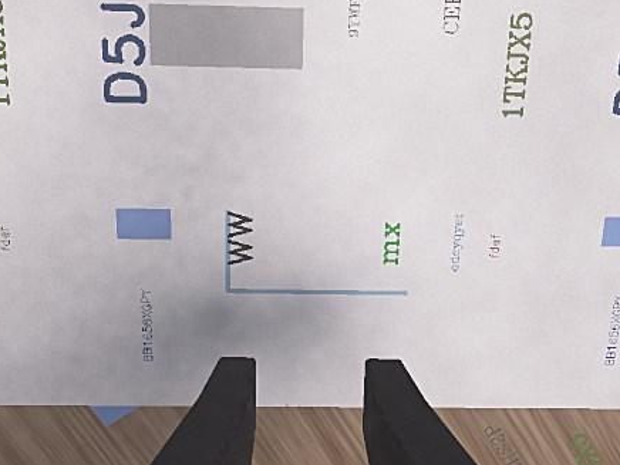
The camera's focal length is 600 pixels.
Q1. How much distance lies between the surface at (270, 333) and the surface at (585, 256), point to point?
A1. Approximately 10.5 centimeters.

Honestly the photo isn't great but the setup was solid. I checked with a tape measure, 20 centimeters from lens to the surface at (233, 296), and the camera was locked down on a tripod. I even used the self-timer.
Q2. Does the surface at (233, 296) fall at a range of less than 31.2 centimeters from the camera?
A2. Yes.

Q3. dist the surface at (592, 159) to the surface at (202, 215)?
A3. Approximately 12.6 centimeters.

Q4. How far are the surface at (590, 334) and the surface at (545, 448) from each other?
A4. Approximately 4.5 centimeters.

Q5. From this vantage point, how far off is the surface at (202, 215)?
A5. Approximately 19.2 centimeters.

